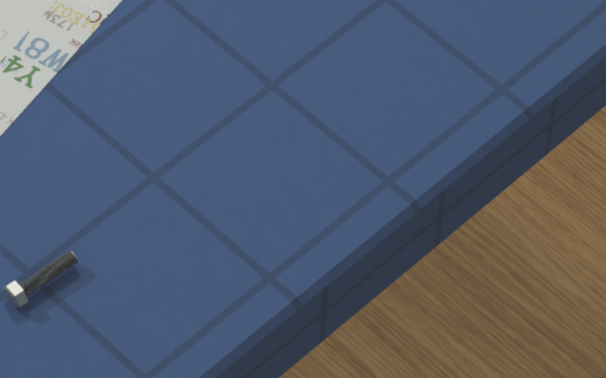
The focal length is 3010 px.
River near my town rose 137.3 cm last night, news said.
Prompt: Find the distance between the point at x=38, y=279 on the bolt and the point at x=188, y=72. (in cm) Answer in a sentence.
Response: A straight line from the point at x=38, y=279 on the bolt to the point at x=188, y=72 would be 7.8 cm long.

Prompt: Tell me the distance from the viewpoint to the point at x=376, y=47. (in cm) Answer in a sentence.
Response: The camera sees the point at x=376, y=47 at a depth of 80.5 cm.

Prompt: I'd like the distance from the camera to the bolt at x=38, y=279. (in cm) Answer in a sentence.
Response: The camera sees the bolt at x=38, y=279 at a depth of 75.5 cm.

